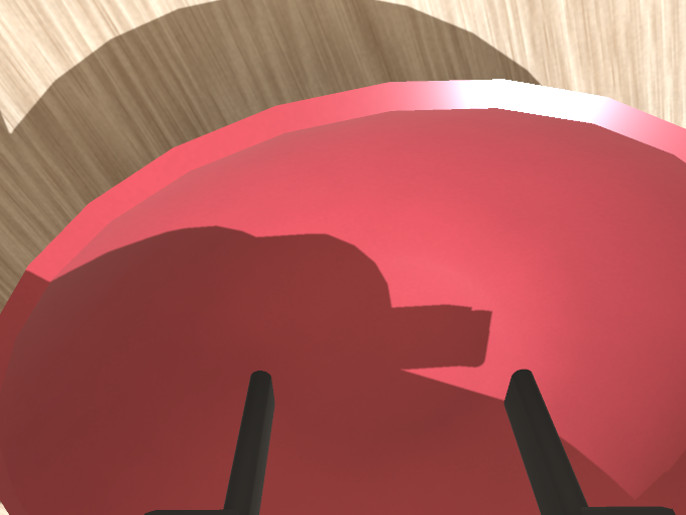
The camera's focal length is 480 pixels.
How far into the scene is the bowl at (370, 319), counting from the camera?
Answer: About 11 centimetres.
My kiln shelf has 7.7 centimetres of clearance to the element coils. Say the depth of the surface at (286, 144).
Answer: About 6 centimetres.
